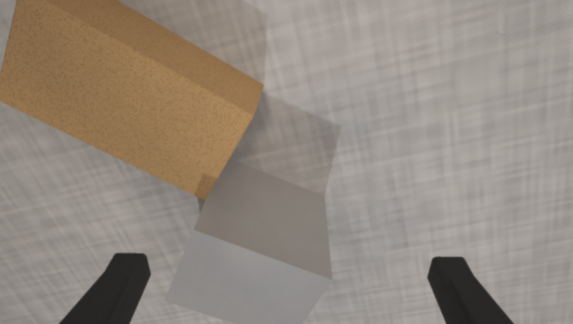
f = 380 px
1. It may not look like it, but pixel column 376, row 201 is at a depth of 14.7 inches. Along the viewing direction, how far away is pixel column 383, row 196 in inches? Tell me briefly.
14.6 inches.
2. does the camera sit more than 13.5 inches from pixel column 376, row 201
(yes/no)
Yes.
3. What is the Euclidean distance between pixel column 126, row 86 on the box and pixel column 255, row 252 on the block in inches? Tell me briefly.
Straight line: 5.6 inches.
